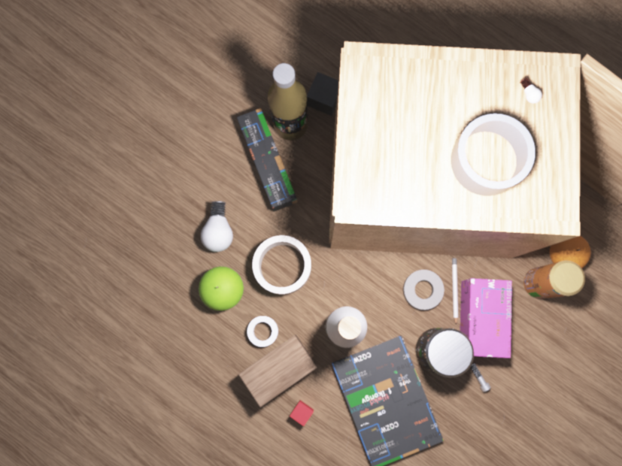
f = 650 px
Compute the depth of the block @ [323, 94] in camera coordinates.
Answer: Estimated at 109.7 centimetres.
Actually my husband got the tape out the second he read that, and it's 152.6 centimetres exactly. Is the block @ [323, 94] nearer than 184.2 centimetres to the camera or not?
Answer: Yes
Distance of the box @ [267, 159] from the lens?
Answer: The camera is 151.8 centimetres from the box @ [267, 159].
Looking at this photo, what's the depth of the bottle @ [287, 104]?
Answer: 135.6 centimetres.
